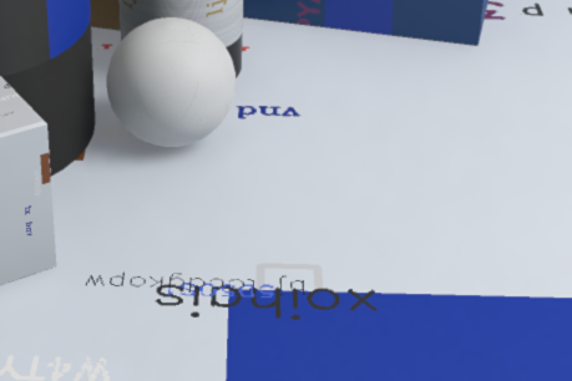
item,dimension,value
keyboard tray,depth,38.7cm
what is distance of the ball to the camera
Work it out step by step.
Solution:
Real span ~ 4.0 cm
Edge pixels: (125, 127), (216, 37)
Apparent span = sqrt((216 - 125)**2 + (127 - 37)**2) = 128 px
Focal length ~ 1330 px
Distance from the camera = focal length * real span / apparent span = 1330 * 4.0 / 128 = 41.6 cm
